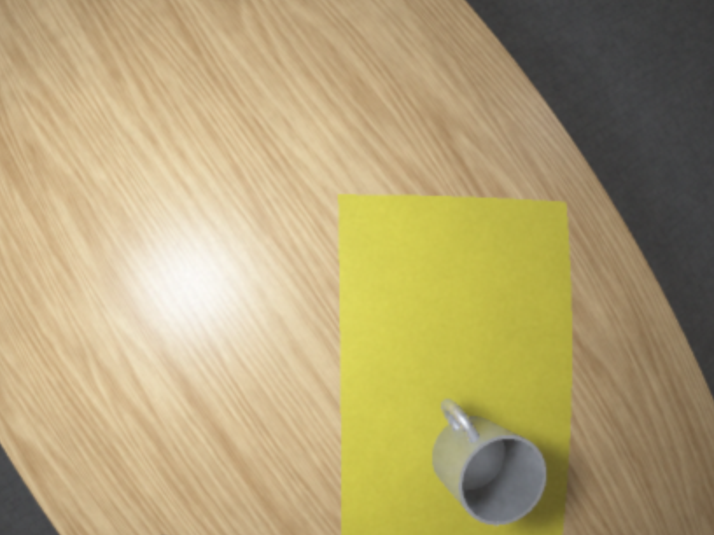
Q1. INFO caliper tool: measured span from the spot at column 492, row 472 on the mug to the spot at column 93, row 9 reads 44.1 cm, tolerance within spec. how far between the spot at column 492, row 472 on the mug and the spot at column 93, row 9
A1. 44.1 cm

